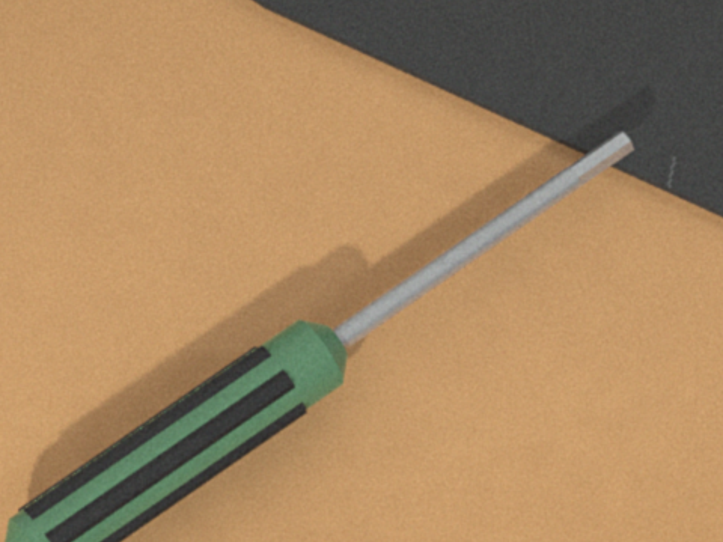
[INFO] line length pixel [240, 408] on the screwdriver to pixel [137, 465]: 1.7 cm
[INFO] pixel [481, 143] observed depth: 82.6 cm
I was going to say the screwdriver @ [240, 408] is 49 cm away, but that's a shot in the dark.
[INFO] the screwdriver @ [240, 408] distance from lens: 79.5 cm
